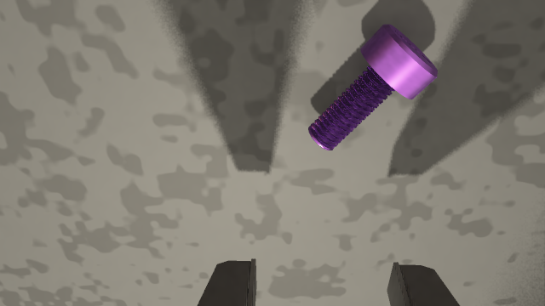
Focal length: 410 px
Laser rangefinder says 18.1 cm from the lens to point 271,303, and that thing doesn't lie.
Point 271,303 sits 18.1 cm from the camera.
